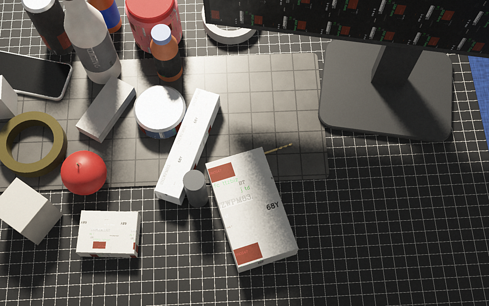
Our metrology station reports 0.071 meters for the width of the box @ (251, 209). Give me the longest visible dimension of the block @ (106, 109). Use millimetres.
83 millimetres

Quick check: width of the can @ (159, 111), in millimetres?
65 millimetres

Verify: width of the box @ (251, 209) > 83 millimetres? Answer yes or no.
no

